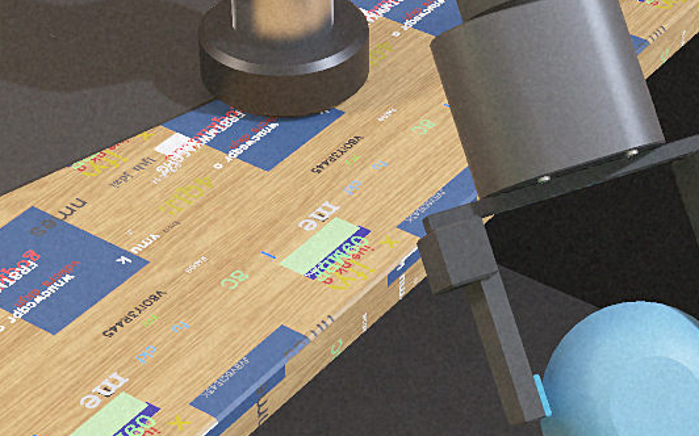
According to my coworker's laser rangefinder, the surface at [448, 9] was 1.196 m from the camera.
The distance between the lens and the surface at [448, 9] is 1.196 m.
